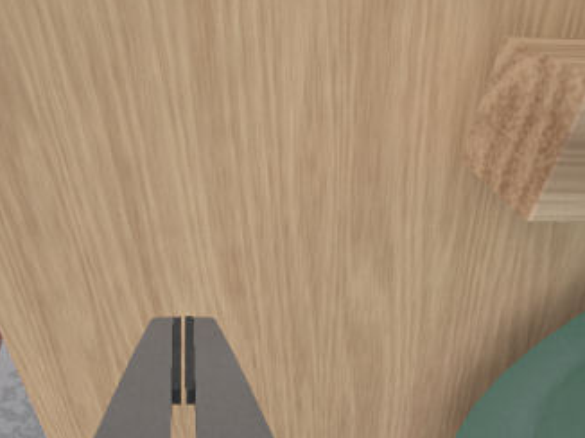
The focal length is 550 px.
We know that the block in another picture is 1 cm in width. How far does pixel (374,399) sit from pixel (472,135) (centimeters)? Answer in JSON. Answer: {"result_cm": 14}
